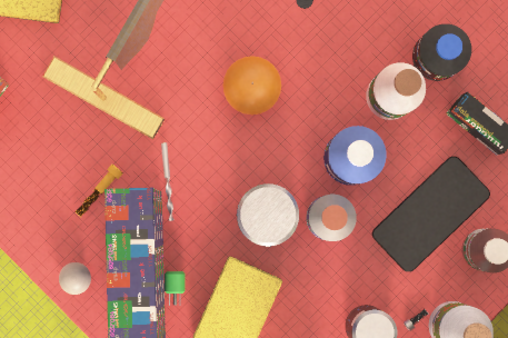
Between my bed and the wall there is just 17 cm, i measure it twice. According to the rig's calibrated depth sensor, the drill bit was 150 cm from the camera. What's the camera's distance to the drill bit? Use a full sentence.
In camera coordinates, the drill bit has a depth of 150 cm.
